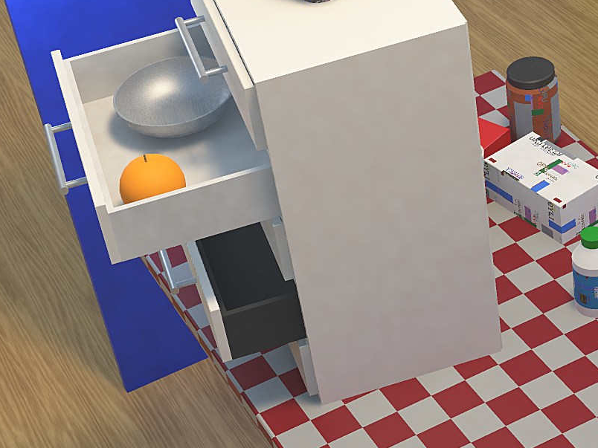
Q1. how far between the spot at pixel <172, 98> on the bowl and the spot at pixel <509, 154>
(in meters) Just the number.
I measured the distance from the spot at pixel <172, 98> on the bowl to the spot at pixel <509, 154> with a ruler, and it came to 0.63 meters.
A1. 0.63

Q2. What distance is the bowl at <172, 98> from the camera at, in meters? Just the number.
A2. 2.63

